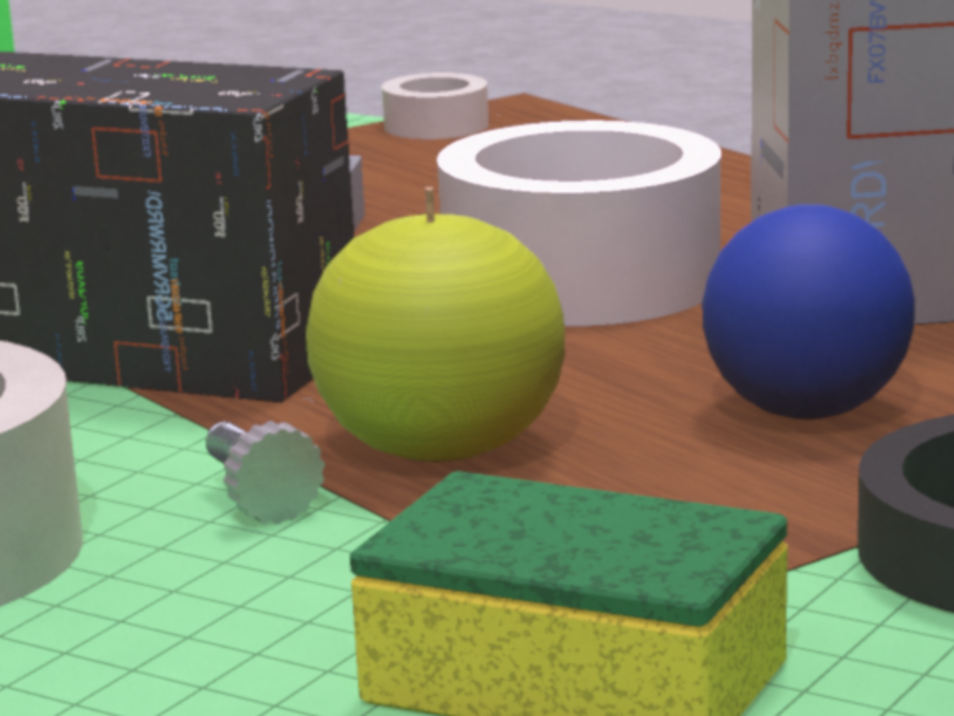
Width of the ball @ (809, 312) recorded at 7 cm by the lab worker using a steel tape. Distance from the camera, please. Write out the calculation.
Physical size ≈ 7.0 cm (given)
Opposite edges: (703, 311), (913, 311)
Size in pixels = 913 - 703 = 210 px
Focal length ≈ 2610 px
Distance = focal length · physical size / size in pixels = 2610 · 7.0 / 210 = 87.0 cm
